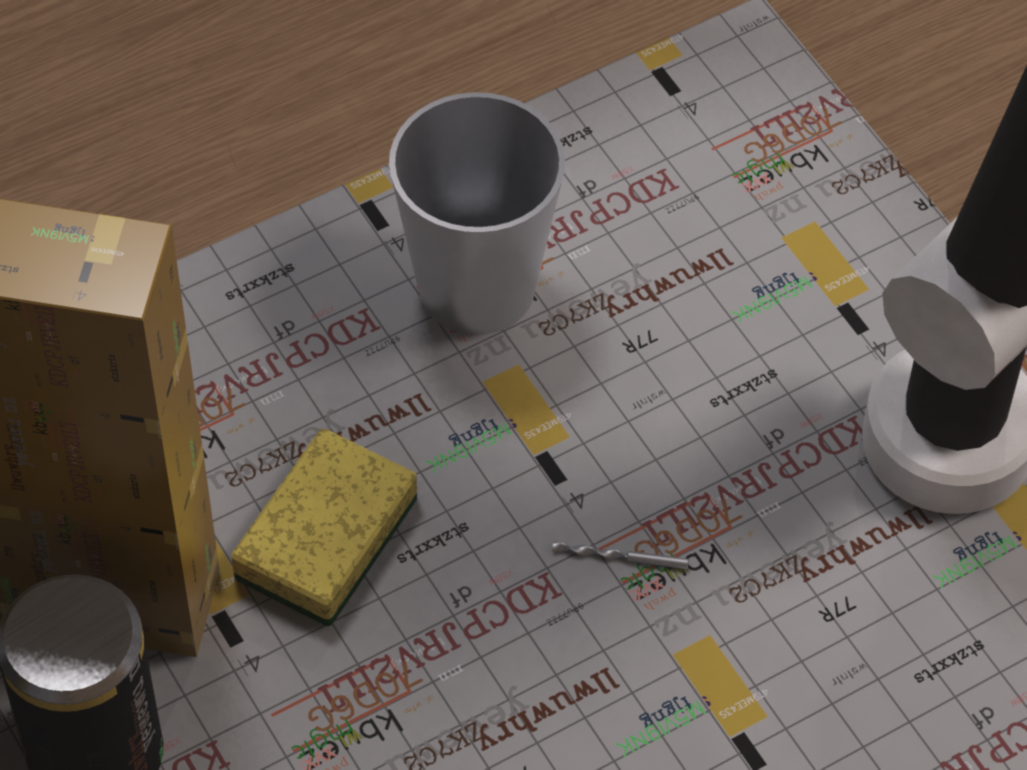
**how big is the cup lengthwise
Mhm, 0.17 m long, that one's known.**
0.17 m

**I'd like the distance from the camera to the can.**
1.8 m

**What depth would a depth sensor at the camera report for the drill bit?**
2.03 m

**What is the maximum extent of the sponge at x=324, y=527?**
0.12 m

